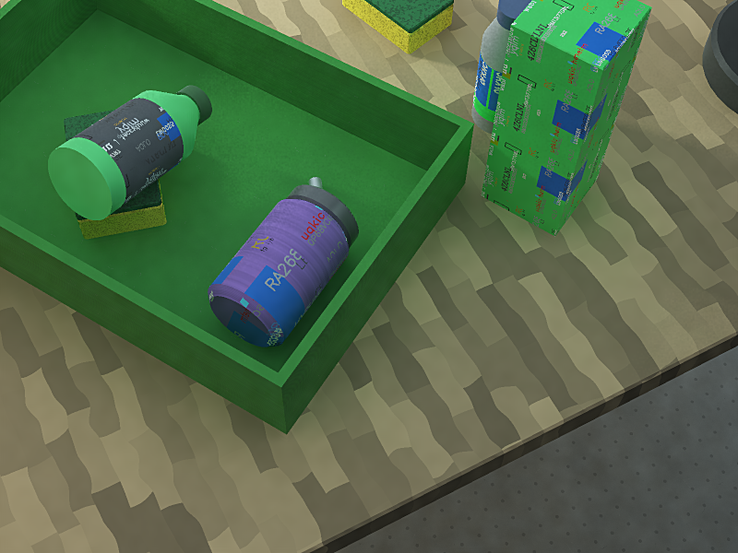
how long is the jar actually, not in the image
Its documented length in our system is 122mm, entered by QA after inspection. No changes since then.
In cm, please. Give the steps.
True size ≈ 12.2 cm (as stated)
So the length is 12.2 cm.
